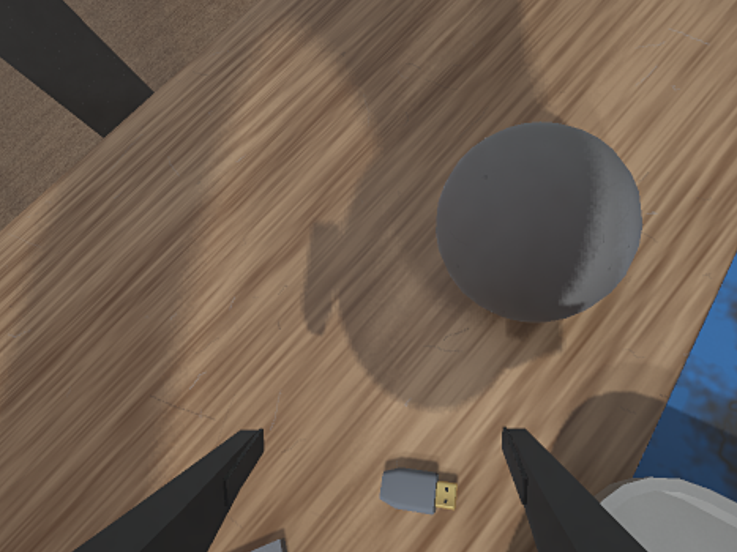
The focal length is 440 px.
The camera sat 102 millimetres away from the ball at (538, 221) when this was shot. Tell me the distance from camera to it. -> 102 millimetres
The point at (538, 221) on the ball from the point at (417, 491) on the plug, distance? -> about 89 millimetres
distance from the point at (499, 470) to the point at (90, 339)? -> about 187 millimetres
